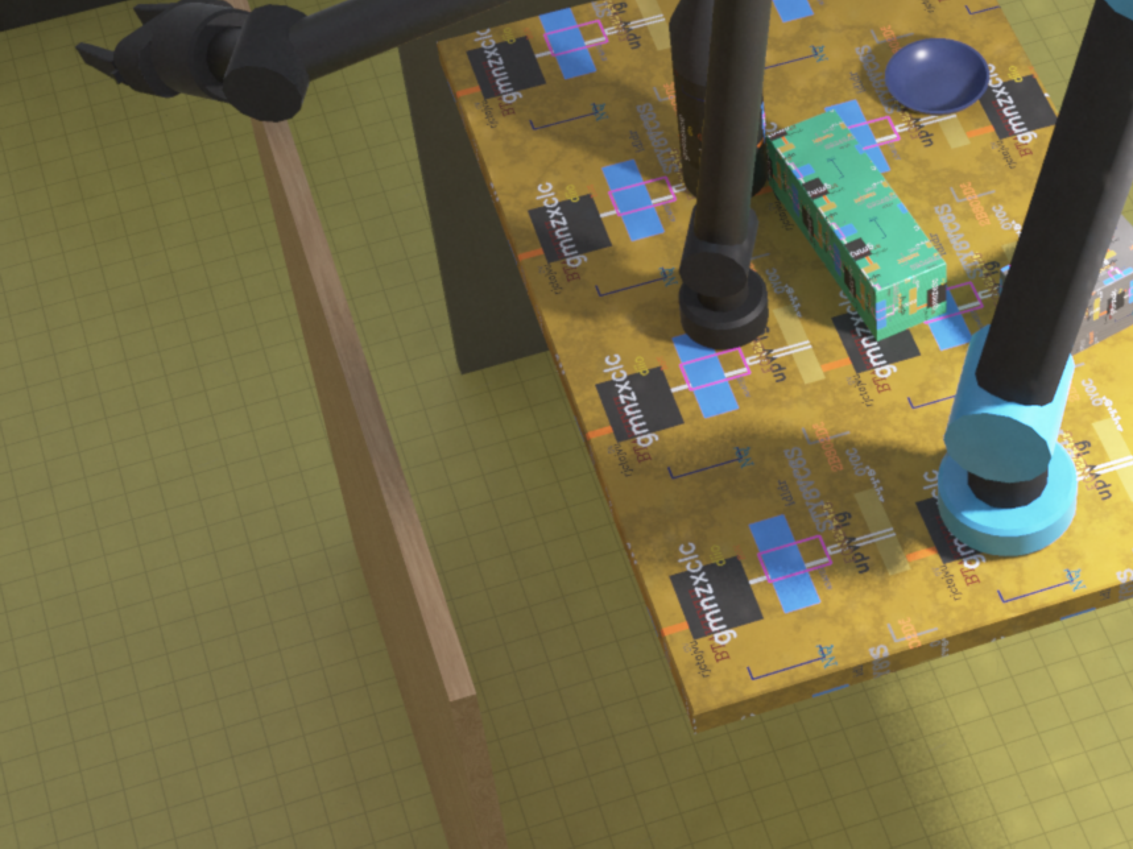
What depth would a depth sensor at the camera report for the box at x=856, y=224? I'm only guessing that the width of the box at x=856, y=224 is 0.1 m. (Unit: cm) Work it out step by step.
True span ~ 8.4 cm
Edge pixels: (816, 251), (895, 196)
Apparent span = sqrt((895 - 816)**2 + (251 - 196)**2) = 96 px
Focal length ~ 3190 px
Depth = focal length * true span / apparent span = 3190 * 8.4 / 96 = 279.1 cm
